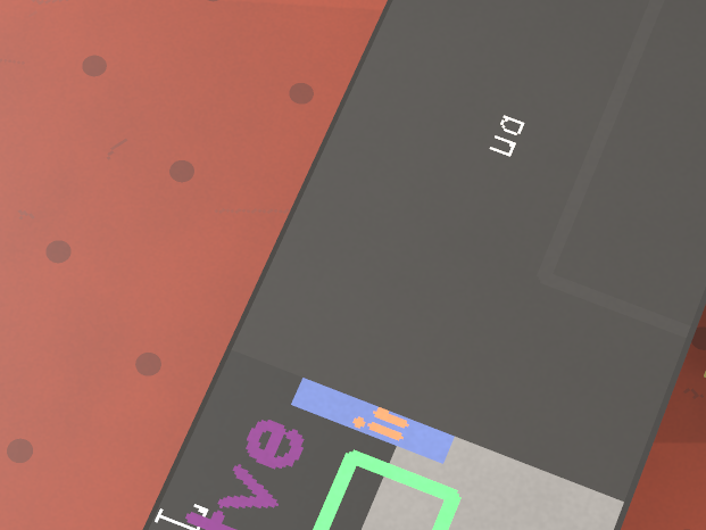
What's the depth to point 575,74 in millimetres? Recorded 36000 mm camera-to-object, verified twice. That 36000 mm doesn't fit this picture. I'd estimate 383 mm.
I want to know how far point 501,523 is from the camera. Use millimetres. Maybe 354 mm.
